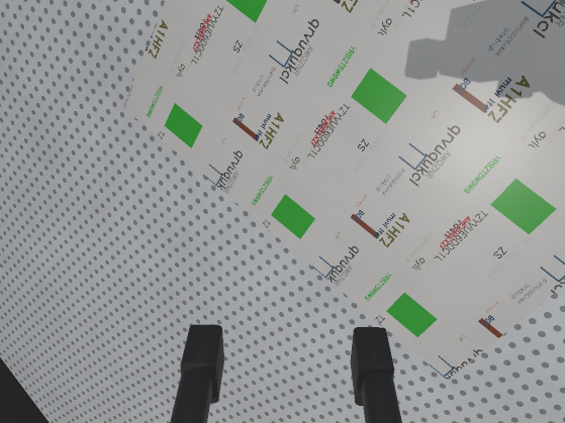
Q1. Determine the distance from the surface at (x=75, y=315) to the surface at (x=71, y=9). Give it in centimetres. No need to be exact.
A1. 28

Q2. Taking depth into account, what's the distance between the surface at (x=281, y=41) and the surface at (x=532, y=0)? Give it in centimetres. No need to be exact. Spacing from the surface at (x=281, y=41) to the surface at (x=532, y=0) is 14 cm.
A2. 14

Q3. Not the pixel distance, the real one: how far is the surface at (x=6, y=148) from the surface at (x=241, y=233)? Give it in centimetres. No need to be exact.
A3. 24

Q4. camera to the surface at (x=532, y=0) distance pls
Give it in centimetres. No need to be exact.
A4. 26

